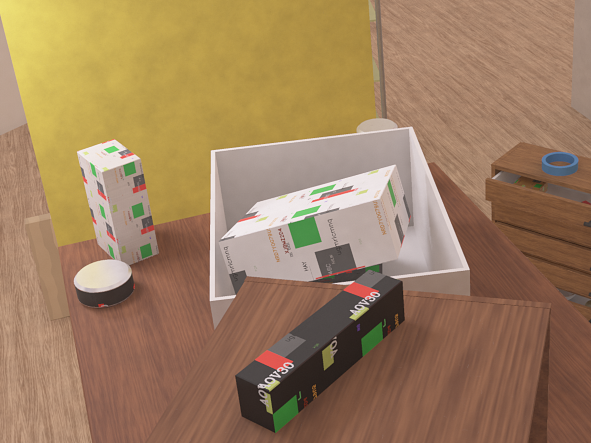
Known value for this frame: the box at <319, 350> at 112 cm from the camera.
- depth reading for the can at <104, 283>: 193 cm
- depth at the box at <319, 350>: 112 cm
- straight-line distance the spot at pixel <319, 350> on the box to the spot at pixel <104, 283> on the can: 90 cm
